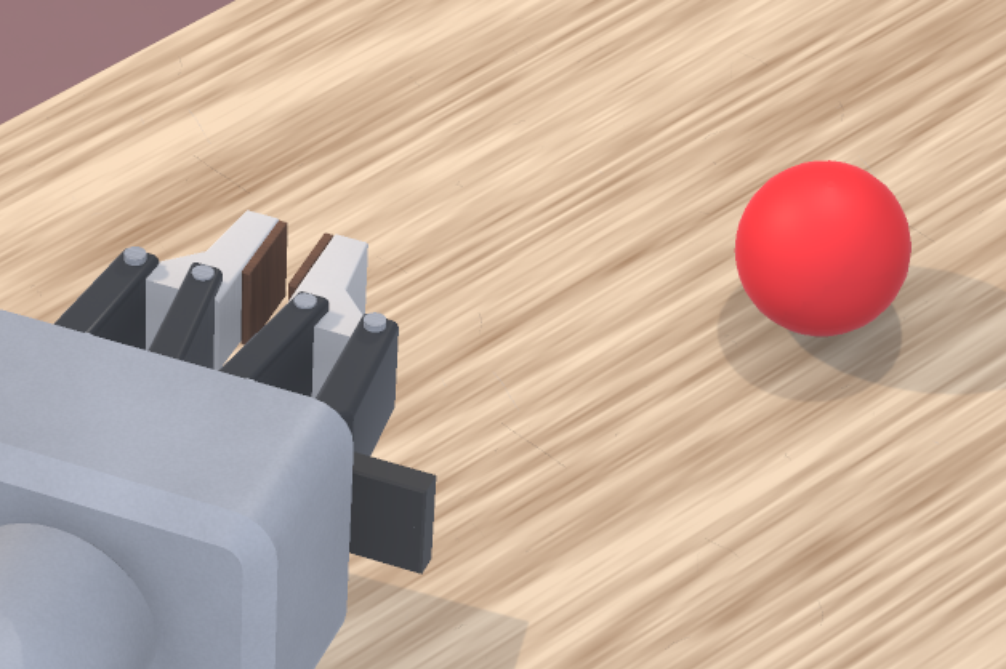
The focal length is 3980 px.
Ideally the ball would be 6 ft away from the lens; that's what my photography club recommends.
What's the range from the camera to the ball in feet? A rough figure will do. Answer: Roughly 4 ft
